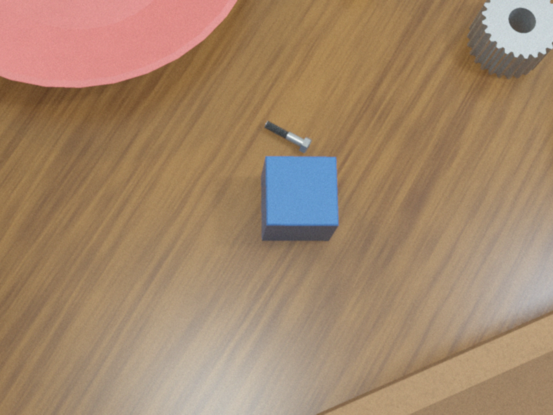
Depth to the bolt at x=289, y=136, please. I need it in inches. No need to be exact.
15 inches.
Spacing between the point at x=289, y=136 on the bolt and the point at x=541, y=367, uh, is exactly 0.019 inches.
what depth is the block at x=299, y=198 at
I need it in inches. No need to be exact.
14 inches.
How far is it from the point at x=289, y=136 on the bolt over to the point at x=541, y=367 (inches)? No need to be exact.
0.019 inches can't be right. It looks like about 6 inches.
